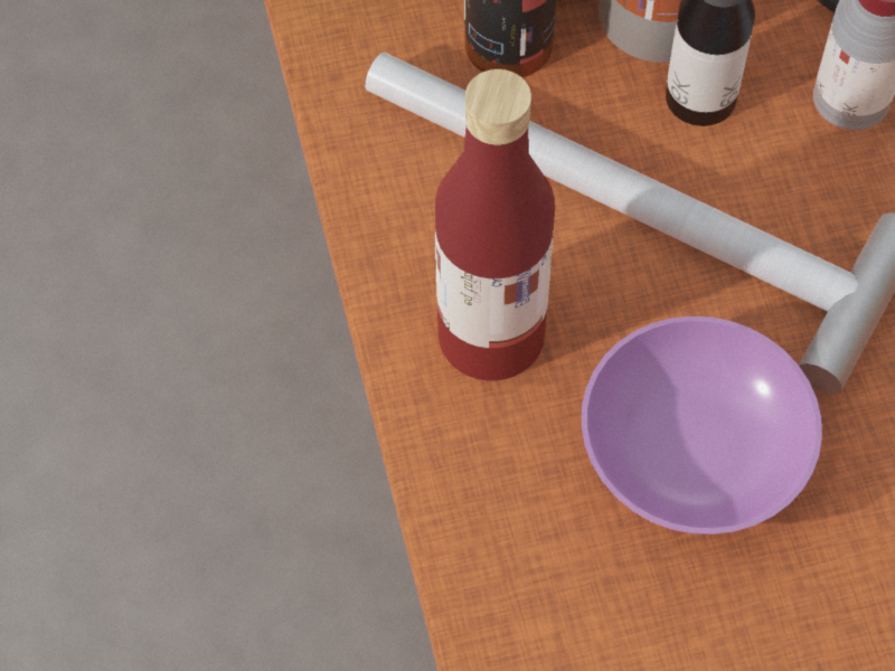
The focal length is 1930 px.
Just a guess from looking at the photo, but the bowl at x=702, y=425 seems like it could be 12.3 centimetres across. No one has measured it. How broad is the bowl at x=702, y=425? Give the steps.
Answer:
Distance ≈ 101.8 cm
Opposite edges: (582, 425), (820, 425)
Size in pixels = 820 − 582 = 238 px
Physical size = distance × size in pixels ÷ focal length = 101.8 × 238 ÷ 1930 = 12.6 cm
